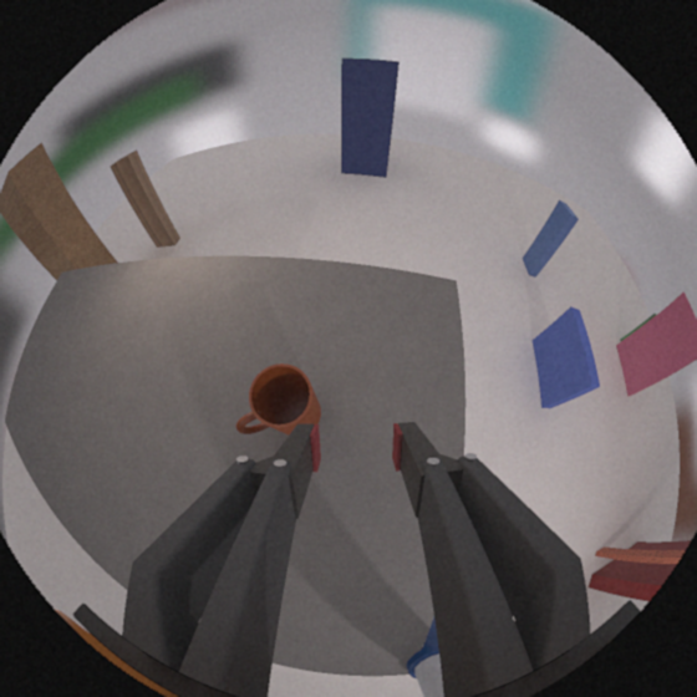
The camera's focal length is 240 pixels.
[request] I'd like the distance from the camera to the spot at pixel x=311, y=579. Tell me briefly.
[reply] Roughly 22.1 centimeters.
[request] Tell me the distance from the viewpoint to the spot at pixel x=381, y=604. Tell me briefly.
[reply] 20.2 centimeters from the camera.
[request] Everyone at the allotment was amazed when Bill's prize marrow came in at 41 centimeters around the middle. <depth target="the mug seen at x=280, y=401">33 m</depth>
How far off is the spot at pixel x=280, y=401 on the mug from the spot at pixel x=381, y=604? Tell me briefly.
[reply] Around 33.7 centimeters, point to point.
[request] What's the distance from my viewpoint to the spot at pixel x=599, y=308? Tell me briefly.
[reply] Depth: 151.3 centimeters.
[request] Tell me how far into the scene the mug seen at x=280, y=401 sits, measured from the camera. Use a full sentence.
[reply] Roughly 32.9 centimeters. The 33 m figure must have the wrong number or unit.
